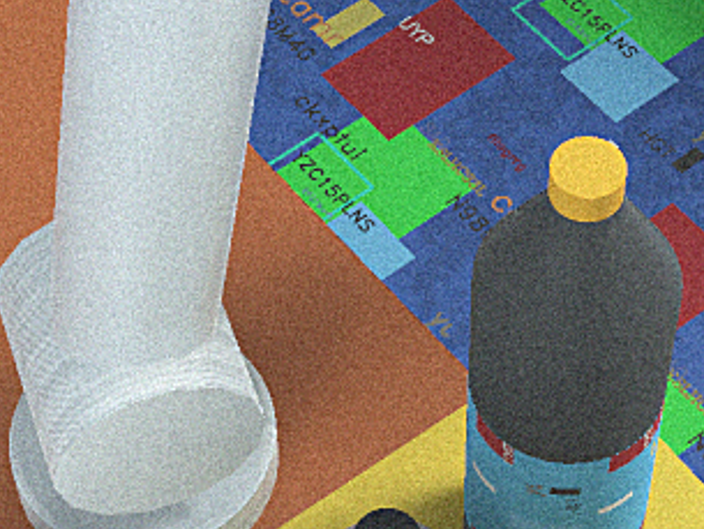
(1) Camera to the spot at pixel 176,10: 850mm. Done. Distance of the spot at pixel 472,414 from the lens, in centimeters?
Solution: 102.3
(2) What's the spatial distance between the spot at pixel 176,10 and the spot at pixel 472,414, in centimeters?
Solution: 26.5
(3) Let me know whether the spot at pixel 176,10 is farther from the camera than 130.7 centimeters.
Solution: No
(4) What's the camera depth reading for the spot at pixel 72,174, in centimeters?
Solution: 95.3
